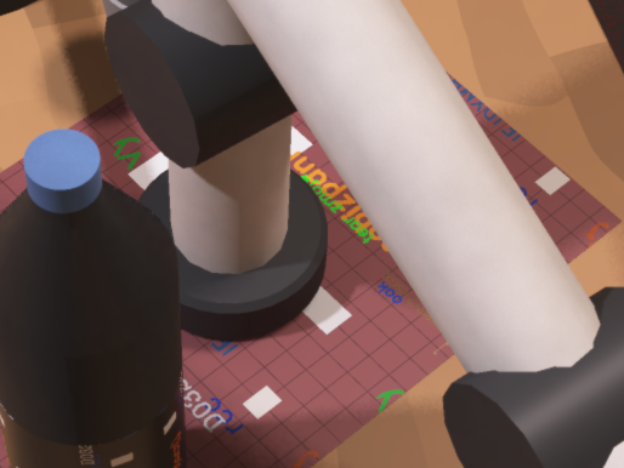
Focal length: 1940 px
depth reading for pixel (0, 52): 119.6 cm.
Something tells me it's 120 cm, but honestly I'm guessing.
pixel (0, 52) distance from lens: 119.6 cm.
